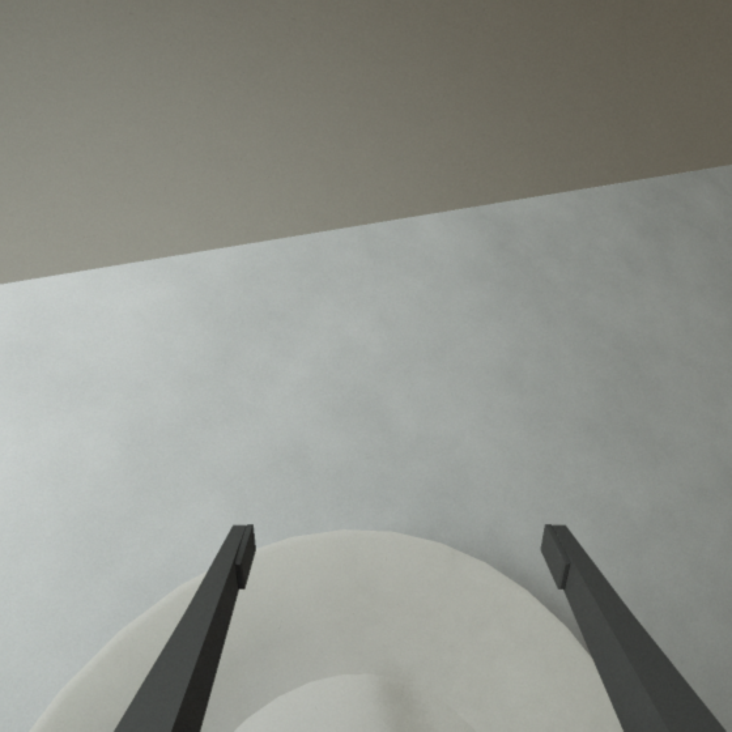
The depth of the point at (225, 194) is 133.6 centimetres.
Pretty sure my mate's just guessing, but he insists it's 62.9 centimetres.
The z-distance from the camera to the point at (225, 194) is 133.6 centimetres.
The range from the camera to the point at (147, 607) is 18.9 centimetres.
